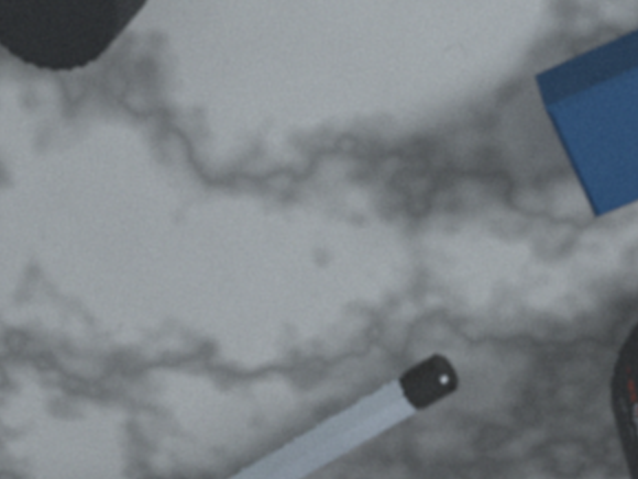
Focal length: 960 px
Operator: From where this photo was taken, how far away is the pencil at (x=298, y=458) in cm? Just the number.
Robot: 24.9
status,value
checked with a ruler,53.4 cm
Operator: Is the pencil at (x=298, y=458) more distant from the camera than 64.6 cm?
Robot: No
